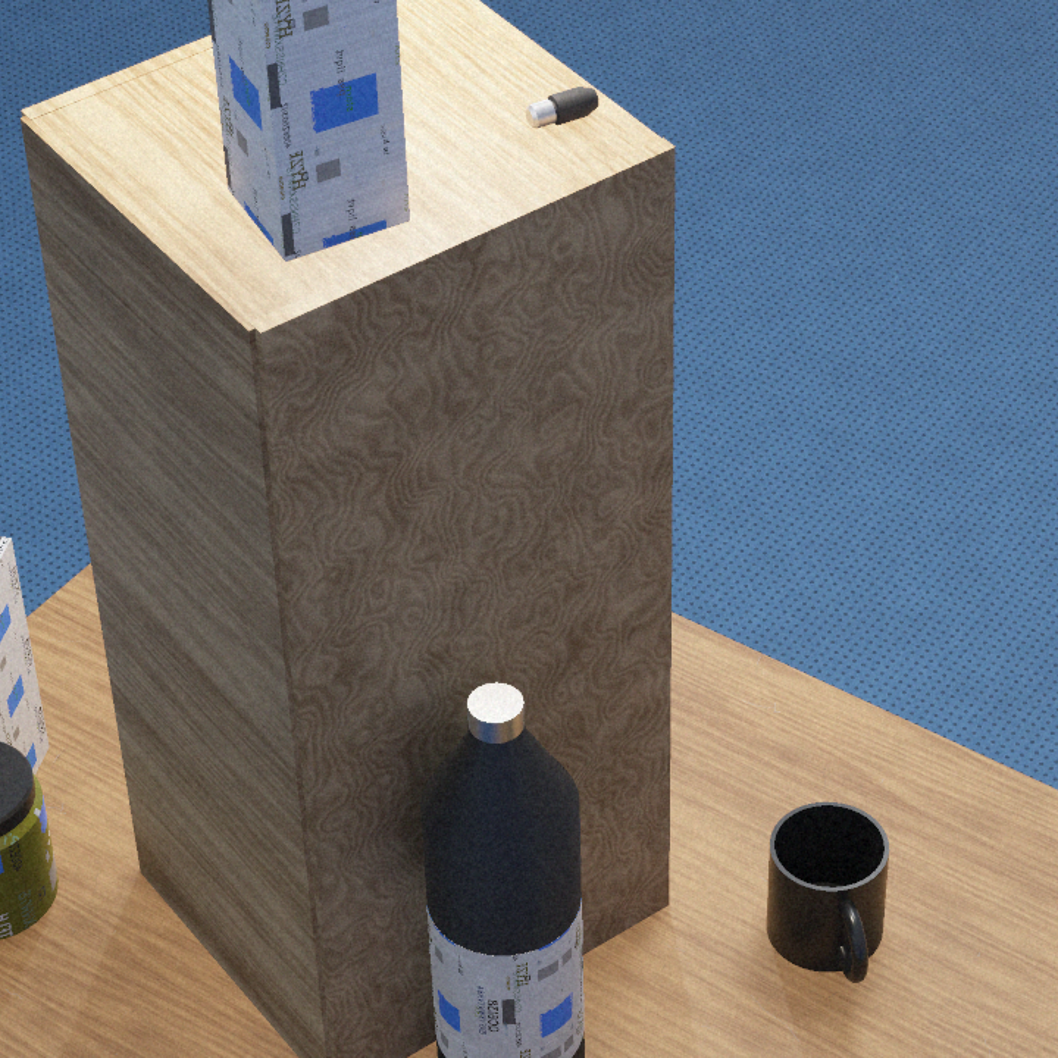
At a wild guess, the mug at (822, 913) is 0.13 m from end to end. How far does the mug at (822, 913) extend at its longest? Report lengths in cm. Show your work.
Distance from the camera ≈ 195.6 cm
Edges: (820, 970), (833, 802)
Span in the image = sqrt((833 - 820)^2 + (970 - 802)^2) = 169 px
Focal length ≈ 3170 px
Physical span = distance from the camera * span in the image / focal length = 195.6 * 169 / 3170 = 10.4 cm
